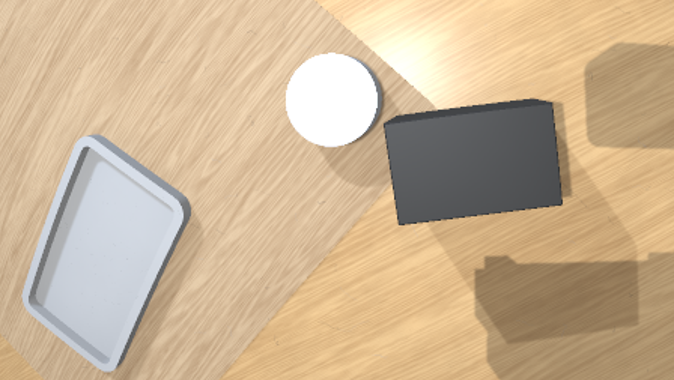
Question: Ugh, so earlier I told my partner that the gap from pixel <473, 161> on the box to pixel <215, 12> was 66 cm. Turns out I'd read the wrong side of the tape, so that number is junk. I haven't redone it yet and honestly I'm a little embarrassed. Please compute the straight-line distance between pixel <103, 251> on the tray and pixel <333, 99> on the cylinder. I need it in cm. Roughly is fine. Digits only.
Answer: 23

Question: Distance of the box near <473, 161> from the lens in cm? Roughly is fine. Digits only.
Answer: 30

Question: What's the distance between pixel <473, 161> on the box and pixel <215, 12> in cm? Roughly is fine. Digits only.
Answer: 21

